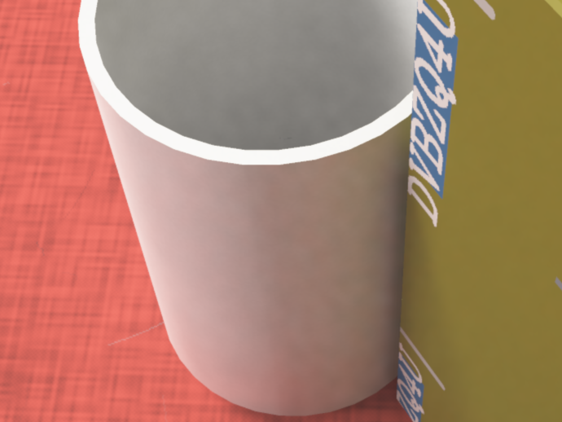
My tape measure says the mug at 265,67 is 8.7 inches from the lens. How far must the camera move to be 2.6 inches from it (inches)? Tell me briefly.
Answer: It works out to 6.1 inches.
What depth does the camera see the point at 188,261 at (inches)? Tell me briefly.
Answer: The depth of the point at 188,261 is 7.3 inches.
